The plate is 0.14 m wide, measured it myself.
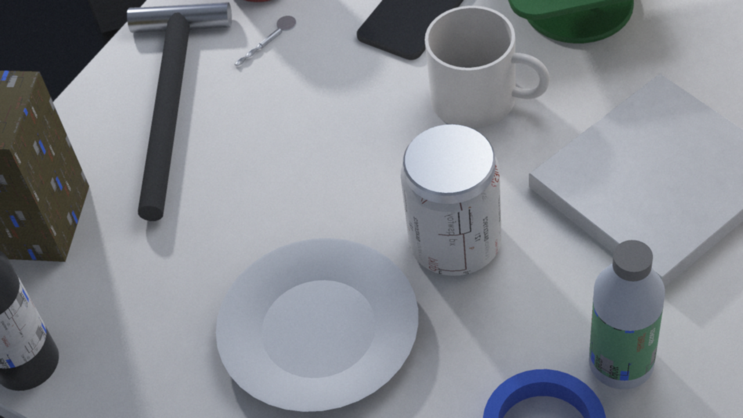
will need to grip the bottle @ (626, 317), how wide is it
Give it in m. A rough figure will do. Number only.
0.04
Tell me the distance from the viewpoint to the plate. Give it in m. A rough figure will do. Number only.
0.91
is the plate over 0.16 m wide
No.
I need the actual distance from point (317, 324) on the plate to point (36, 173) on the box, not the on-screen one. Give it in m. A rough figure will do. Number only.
0.22
